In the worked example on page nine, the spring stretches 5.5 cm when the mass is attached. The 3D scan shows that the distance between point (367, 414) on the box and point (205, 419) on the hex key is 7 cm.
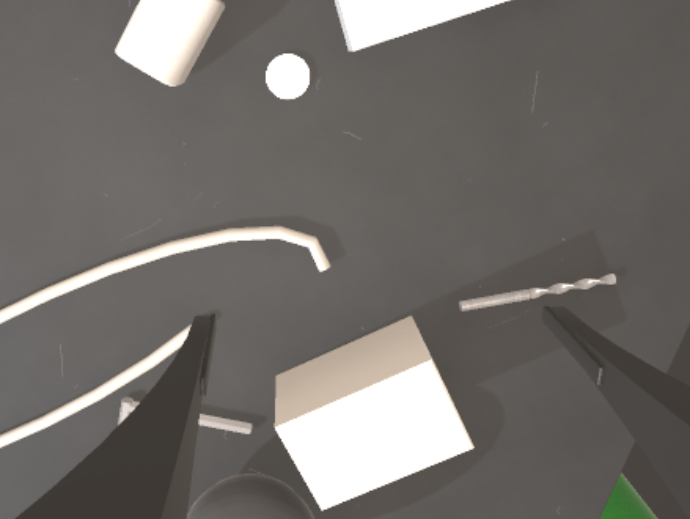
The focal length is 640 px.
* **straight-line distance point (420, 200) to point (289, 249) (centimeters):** 5
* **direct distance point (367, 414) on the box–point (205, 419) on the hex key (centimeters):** 7
